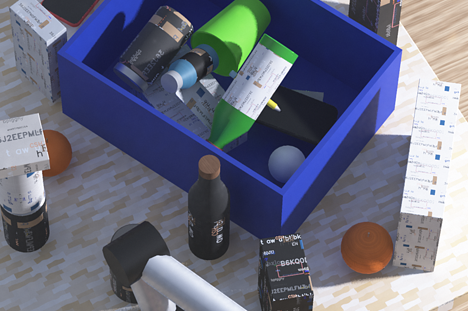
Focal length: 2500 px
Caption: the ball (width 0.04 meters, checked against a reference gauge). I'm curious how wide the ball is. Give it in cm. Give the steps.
Real size ≈ 4.0 cm (given)
Answer: 4.0 cm
